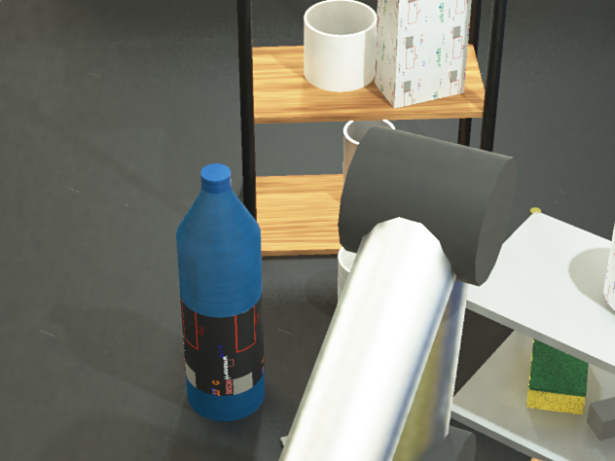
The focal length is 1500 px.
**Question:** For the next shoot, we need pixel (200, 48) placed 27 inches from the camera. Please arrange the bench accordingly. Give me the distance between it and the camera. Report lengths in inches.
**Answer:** approximately 89.6 inches

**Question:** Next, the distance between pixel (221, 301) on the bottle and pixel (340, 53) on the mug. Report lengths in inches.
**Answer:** approximately 14.8 inches

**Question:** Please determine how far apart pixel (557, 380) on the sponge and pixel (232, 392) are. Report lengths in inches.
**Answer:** approximately 14 inches

